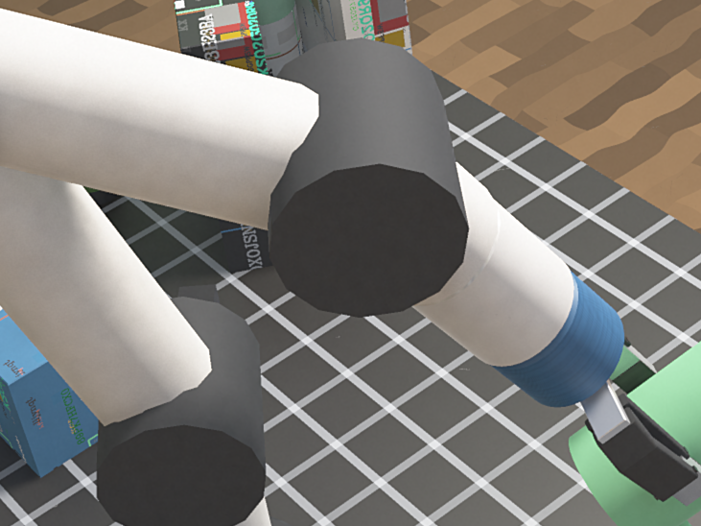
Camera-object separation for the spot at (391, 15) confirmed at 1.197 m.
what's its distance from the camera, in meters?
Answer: 1.197
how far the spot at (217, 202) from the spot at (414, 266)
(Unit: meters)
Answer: 0.09
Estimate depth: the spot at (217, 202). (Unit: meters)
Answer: 0.759
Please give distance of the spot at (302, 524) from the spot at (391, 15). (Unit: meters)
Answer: 0.355
